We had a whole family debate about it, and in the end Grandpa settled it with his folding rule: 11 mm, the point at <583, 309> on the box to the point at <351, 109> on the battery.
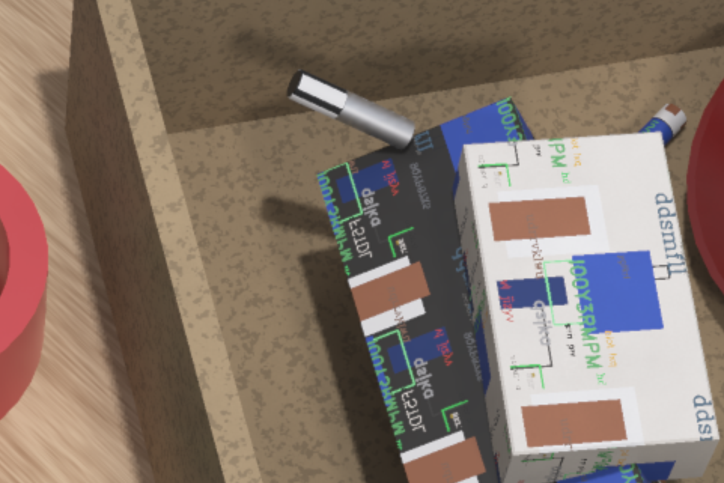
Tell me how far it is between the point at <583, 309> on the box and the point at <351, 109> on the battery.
It looks closer to 11 centimetres, so I'd double-check that 11 mm.
